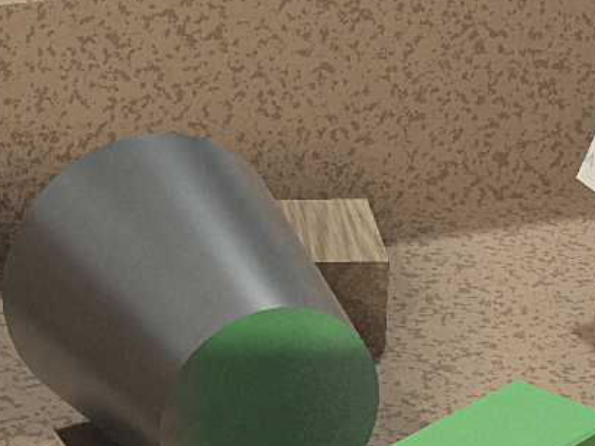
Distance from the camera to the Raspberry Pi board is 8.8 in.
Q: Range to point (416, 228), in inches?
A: Around 28 in.
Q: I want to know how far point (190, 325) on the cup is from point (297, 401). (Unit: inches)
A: Around 1.1 in.
